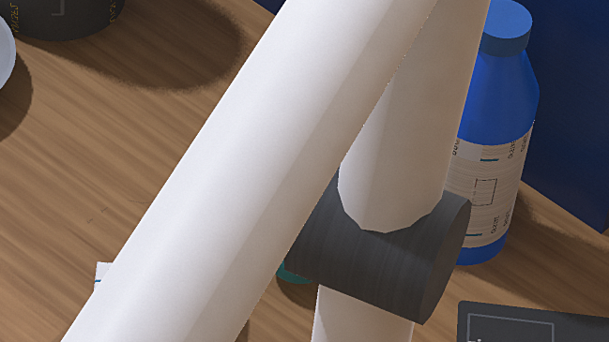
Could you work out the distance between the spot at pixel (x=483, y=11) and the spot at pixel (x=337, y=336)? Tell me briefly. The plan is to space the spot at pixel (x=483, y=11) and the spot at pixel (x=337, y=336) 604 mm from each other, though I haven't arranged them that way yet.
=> Roughly 184 mm in a straight line.
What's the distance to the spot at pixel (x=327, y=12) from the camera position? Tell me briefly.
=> 694 mm.
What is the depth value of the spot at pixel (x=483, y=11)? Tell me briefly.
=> 825 mm, roughly.
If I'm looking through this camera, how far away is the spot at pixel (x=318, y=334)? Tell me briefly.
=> 945 mm from the camera.
